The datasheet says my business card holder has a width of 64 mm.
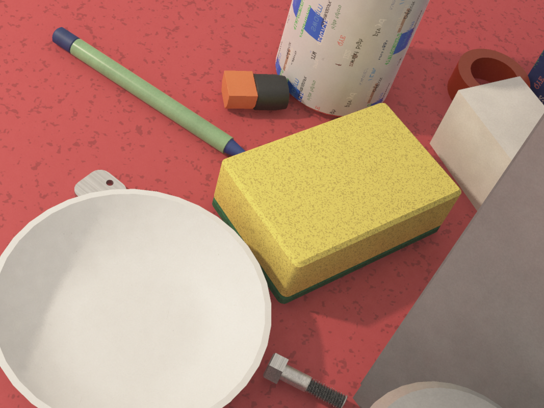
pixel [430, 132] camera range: 507 mm.
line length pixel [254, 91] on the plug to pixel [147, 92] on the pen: 62 mm.
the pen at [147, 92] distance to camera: 466 mm.
